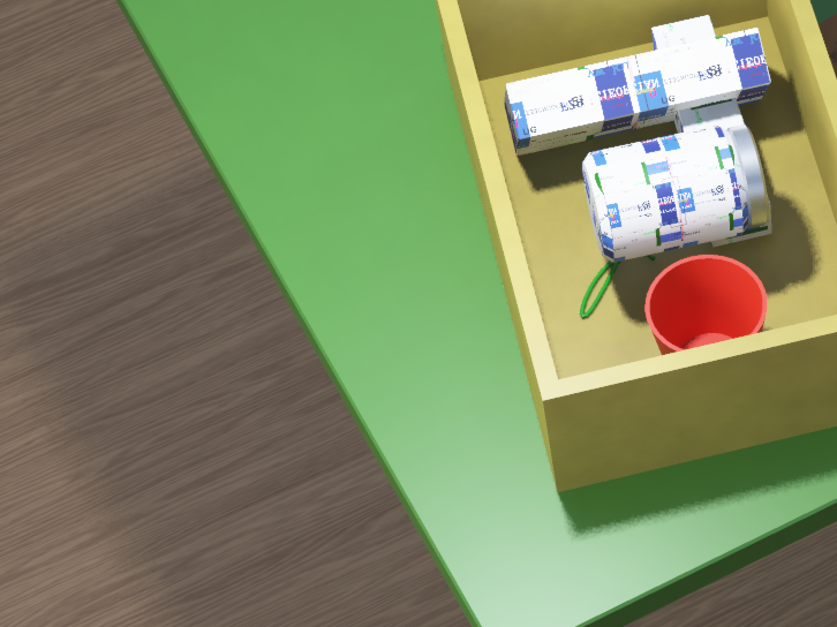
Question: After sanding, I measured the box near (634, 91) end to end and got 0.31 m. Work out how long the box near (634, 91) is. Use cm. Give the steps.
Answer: Physical size ≈ 31.0 cm (as stated)
Answer: 31.0 cm
